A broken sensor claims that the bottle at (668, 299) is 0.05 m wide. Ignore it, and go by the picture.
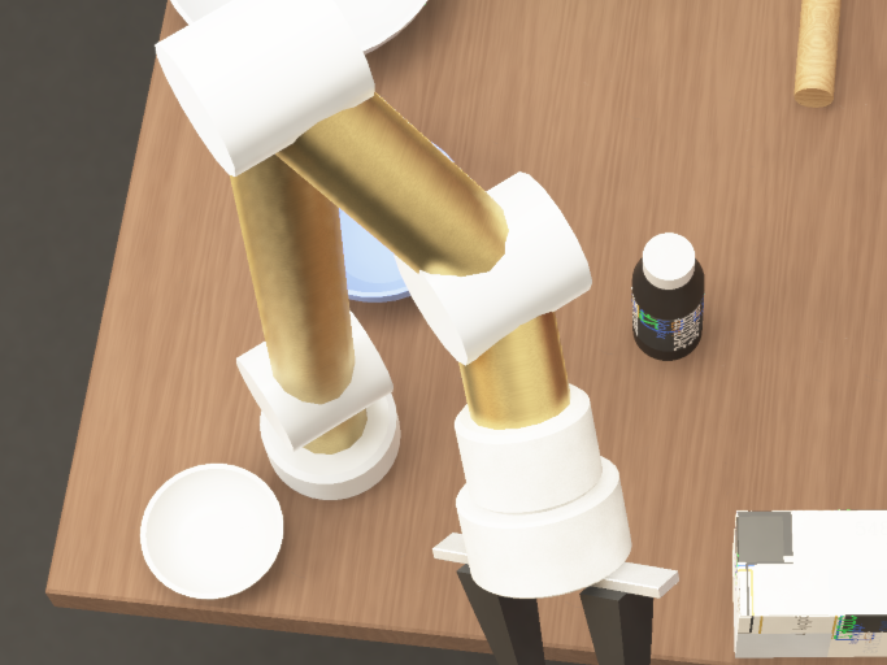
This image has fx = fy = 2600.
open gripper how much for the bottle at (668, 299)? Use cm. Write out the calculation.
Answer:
Depth ≈ 152.2 cm
Edge pixels: (633, 297), (703, 297)
Size in the image = 703 - 633 = 70 px
True size = depth * size in the image / focal length = 152.2 * 70 / 2600 = 4.1 cm
